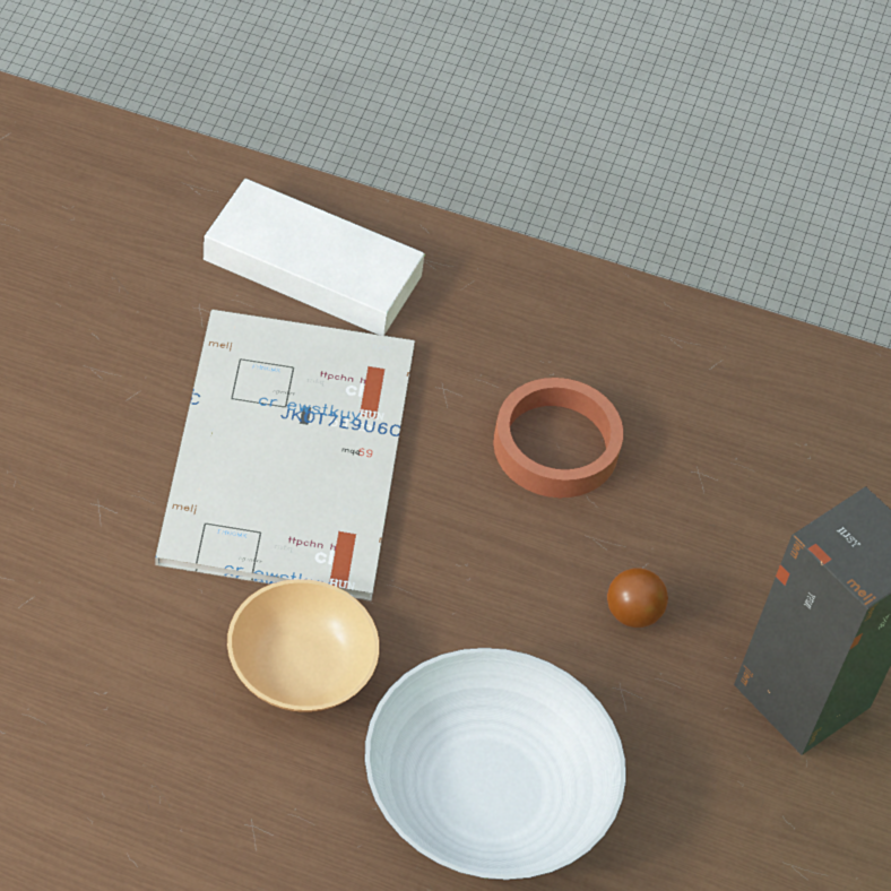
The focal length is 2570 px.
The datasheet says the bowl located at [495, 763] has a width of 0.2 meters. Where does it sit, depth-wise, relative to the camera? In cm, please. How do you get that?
Actual size ≈ 20.0 cm, as given
Edges: (368, 735), (622, 792)
Size in pixels = √((622 - 368)² + (792 - 735)²) = 260 px
Distance = focal length · actual size / size in pixels = 2570 · 20.0 / 260 = 197.7 cm
